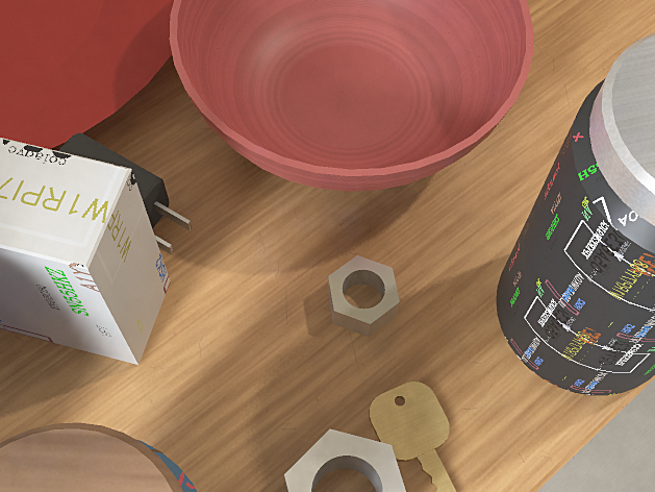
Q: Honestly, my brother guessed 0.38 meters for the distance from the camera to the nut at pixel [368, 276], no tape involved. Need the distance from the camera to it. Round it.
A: roughly 0.34 meters
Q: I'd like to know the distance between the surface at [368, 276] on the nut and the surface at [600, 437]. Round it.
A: roughly 0.98 meters
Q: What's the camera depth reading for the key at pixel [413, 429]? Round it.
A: roughly 0.31 meters
